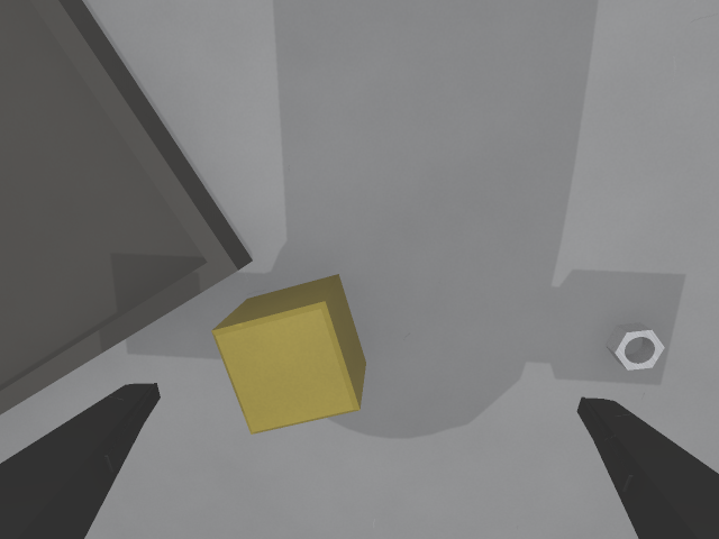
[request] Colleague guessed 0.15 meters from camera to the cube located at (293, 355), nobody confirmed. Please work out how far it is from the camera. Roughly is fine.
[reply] About 0.11 meters.
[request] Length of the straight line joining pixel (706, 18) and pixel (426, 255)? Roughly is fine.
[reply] About 0.1 meters.
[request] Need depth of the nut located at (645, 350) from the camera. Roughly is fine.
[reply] About 0.14 meters.
